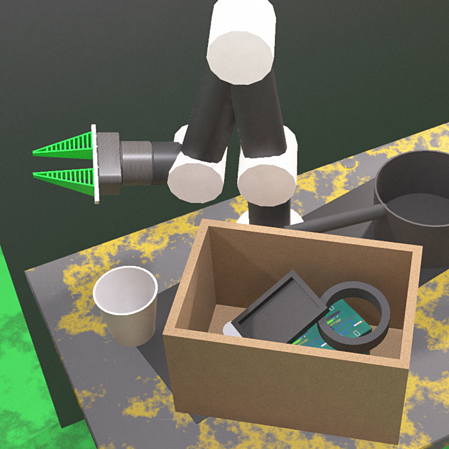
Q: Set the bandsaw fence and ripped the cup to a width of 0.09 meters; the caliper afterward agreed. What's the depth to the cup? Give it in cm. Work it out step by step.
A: Actual size: about 9.0 cm, as given
Opposite edges: (103, 318), (156, 292)
Apparent size = sqrt((156 - 103)^2 + (318 - 292)^2) = 59 px
Focal length: about 950 px
Depth = focal length * actual size / apparent size = 950 * 9.0 / 59 = 144.9 cm
